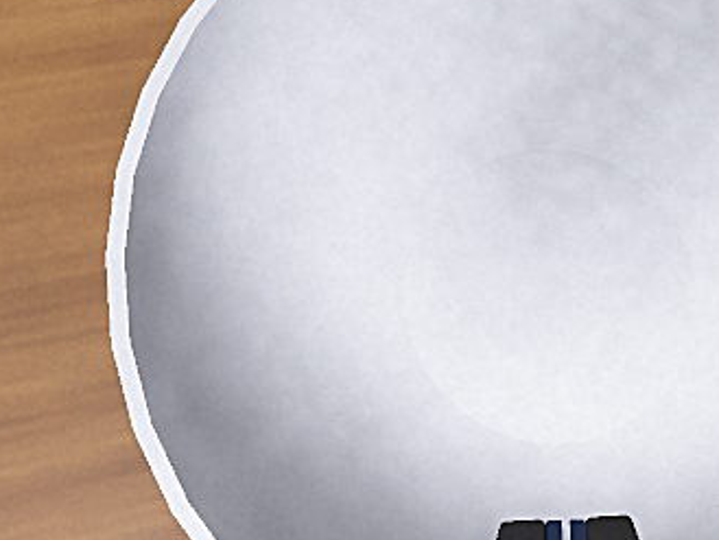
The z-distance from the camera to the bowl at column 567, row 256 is 247 mm.
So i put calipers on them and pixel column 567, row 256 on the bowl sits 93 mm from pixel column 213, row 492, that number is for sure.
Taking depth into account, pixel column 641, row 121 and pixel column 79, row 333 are 130 mm apart.
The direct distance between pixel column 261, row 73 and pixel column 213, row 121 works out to 14 mm.
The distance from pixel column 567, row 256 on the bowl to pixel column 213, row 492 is 93 mm.
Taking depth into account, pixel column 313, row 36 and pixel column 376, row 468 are 88 mm apart.
